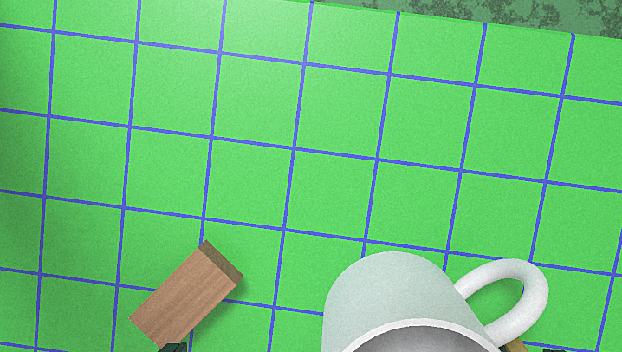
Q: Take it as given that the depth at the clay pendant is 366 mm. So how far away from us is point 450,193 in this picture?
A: Roughly 279 mm
